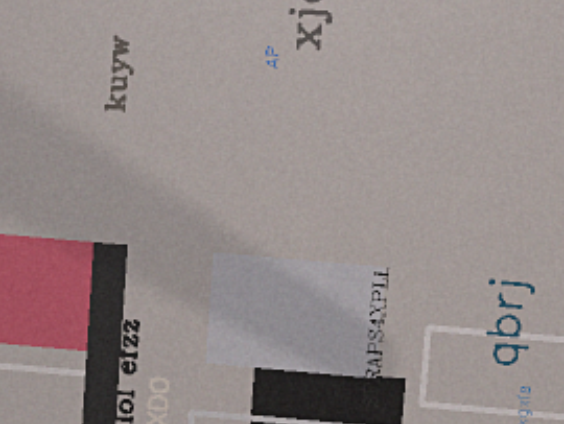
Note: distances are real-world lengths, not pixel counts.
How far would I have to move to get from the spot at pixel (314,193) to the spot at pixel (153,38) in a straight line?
approximately 1.6 inches
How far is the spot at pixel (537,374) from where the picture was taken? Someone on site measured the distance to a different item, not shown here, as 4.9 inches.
approximately 6.3 inches
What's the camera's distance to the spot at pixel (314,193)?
approximately 6.6 inches
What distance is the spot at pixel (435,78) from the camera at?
approximately 6.5 inches
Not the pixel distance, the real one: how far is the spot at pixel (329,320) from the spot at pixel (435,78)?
approximately 1.8 inches
